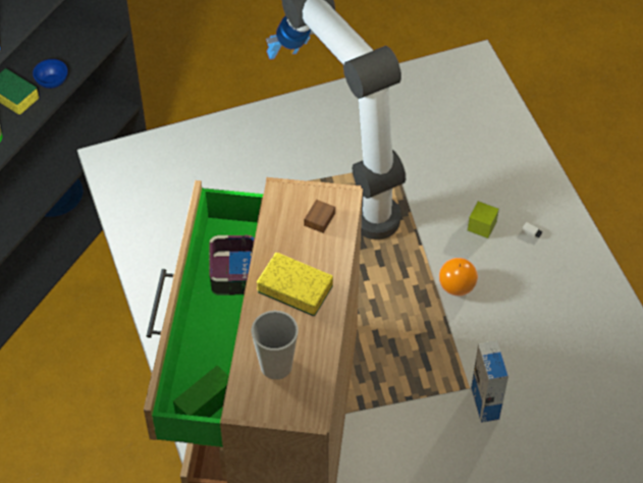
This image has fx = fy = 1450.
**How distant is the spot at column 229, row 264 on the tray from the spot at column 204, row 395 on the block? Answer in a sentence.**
Going straight from the spot at column 204, row 395 on the block to the spot at column 229, row 264 on the tray covers 0.32 m.

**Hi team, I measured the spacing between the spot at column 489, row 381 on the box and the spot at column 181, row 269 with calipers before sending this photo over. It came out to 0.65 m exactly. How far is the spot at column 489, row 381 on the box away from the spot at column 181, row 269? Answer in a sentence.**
The direct distance between the spot at column 489, row 381 on the box and the spot at column 181, row 269 works out to 0.65 m.

